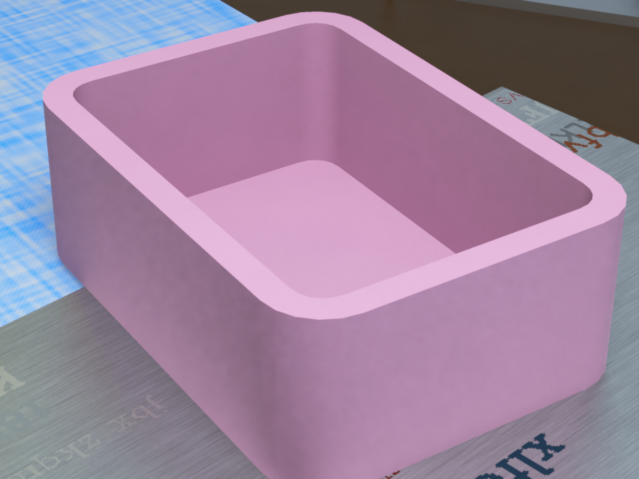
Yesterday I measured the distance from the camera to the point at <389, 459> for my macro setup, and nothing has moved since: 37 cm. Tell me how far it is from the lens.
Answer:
37 cm
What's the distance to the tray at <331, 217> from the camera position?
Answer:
46 cm
